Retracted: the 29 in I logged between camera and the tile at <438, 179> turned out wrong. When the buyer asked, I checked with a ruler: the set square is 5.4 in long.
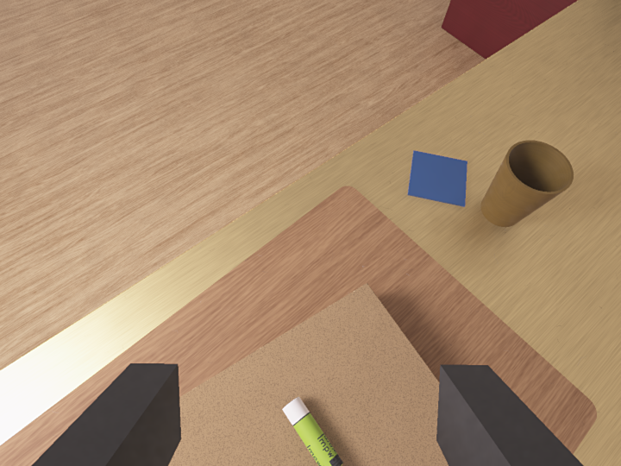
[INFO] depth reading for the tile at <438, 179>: 21.7 in
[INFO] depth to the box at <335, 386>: 14.8 in
